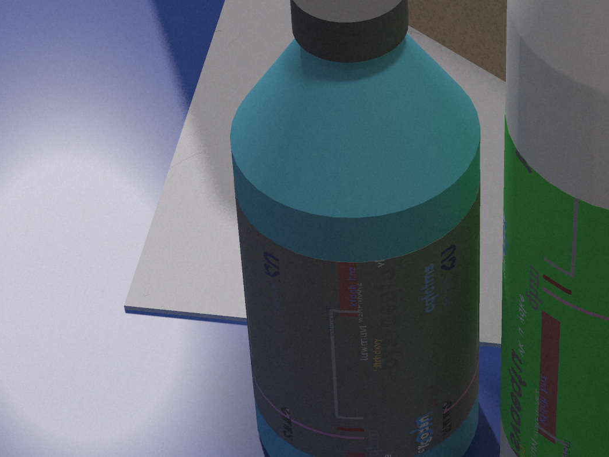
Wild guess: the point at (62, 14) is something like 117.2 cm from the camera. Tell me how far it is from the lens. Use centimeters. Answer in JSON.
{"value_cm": 85.1}
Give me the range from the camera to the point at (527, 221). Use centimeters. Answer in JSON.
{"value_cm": 57.4}
